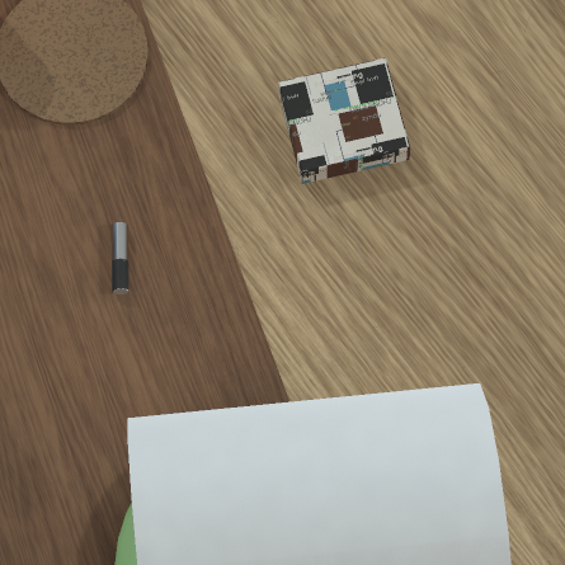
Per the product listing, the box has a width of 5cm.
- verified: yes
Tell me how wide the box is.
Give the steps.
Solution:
True size = 5.0 cm, as given
There's nothing to calculate: the width is 5.0 cm.
